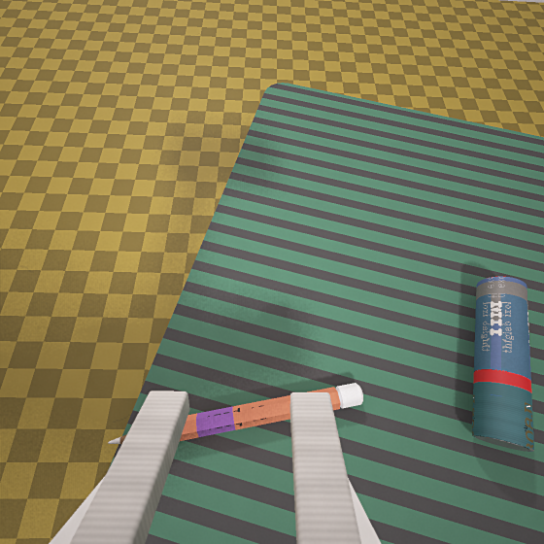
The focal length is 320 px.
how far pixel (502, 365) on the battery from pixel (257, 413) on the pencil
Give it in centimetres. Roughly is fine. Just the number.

9

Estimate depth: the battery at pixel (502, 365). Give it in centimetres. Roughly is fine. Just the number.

12

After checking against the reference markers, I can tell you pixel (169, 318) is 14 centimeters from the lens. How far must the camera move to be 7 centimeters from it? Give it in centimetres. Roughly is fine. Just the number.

7

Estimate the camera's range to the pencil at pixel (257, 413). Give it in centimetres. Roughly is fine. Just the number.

12

